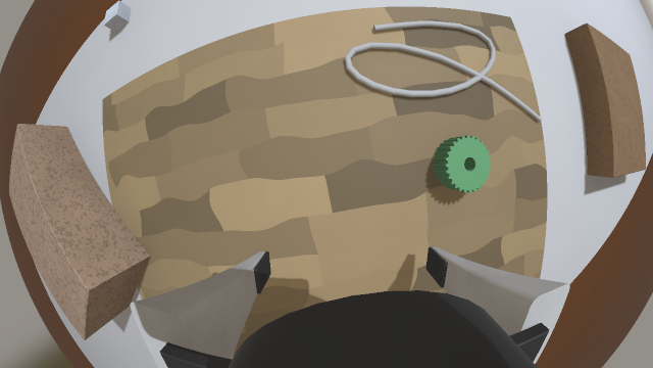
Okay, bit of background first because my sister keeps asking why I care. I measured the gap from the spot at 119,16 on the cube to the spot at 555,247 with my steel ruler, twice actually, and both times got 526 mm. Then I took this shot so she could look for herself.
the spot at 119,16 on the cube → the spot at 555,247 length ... 526 mm
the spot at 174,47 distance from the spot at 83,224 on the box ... 176 mm
